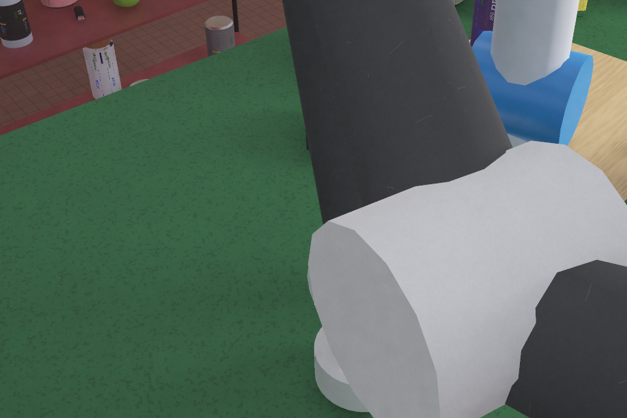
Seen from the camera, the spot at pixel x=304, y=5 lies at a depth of 46.7cm.
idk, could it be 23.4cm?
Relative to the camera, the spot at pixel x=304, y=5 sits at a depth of 46.7cm.
